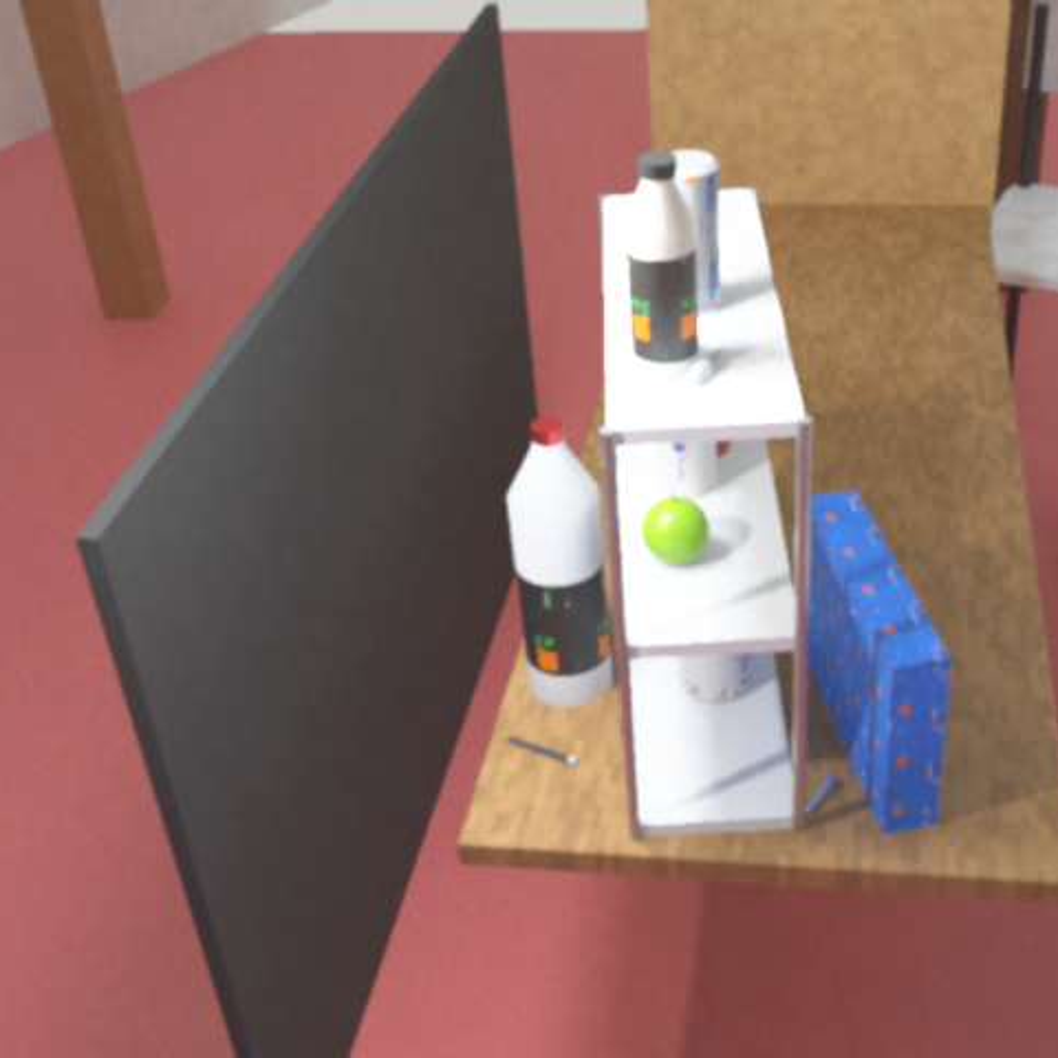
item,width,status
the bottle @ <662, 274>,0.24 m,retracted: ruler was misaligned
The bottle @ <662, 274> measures 0.053 m across.
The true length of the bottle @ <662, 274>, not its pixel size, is 0.181 m.
